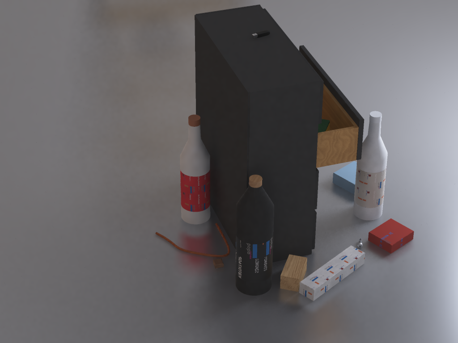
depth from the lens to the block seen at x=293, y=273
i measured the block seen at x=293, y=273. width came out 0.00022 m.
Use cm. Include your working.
0.00022 m can't be right, so I'll go by the picture.
Actual size ~ 5.3 cm
Opposite edges: (283, 268), (303, 276)
Apparent size = sqrt((303 - 283)**2 + (276 - 268)**2) = 22 px
Focal length ~ 1210 px
Depth = focal length * actual size / apparent size = 1210 * 5.3 / 22 = 291.5 cm
